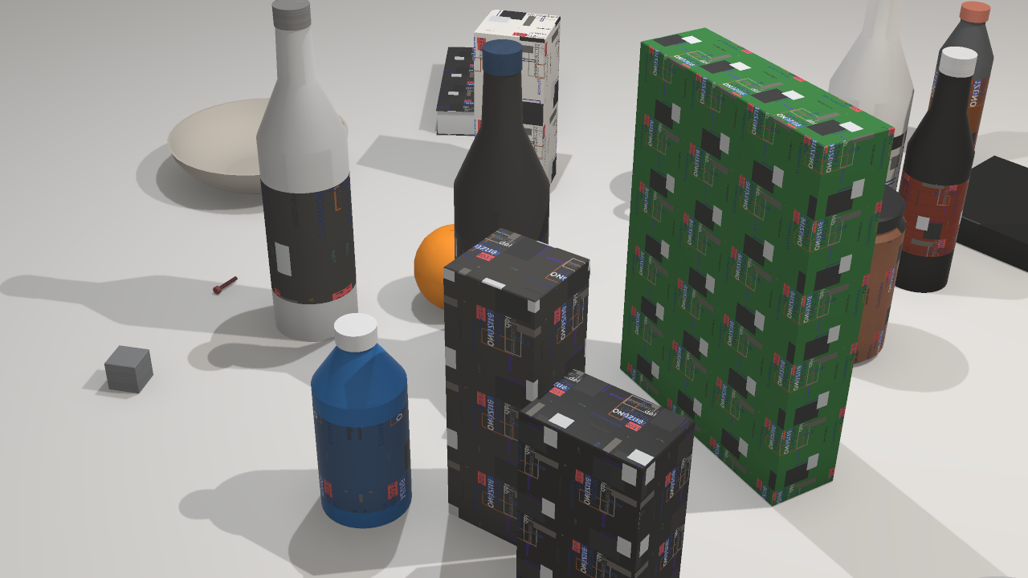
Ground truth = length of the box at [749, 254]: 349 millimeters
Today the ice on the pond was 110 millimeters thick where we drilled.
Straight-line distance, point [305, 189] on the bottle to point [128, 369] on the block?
237 millimeters

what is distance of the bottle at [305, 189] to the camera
The depth is 1252 millimeters.

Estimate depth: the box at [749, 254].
The depth is 1071 millimeters.

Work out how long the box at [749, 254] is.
It's 349 millimeters long.

